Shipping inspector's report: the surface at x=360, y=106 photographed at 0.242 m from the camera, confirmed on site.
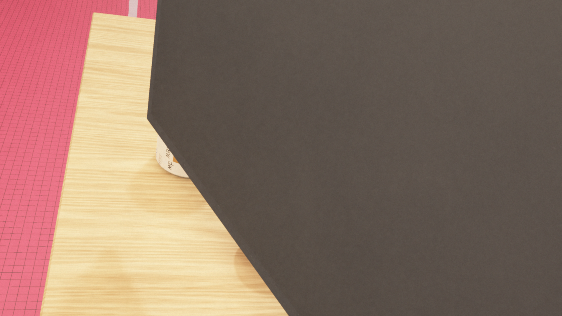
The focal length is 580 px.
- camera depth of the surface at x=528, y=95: 0.177 m
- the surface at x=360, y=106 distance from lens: 0.242 m
